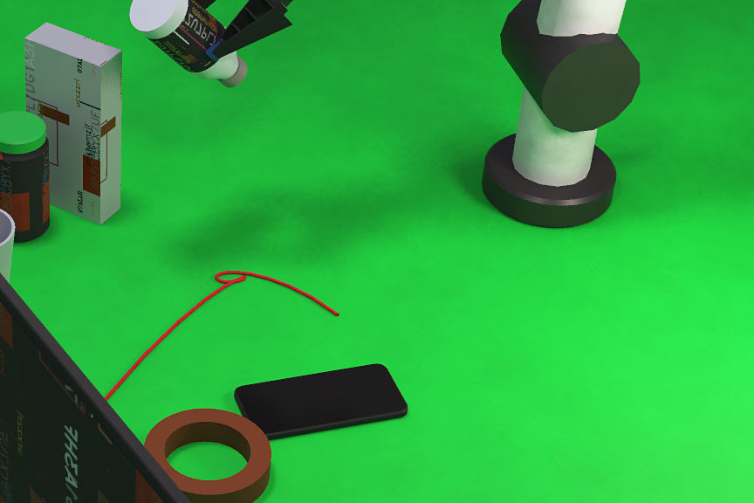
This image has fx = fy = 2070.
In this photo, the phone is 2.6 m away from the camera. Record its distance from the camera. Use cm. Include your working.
Distance ≈ 260.0 cm (from the question)
No estimate is needed, so the answer is 260.0 cm.
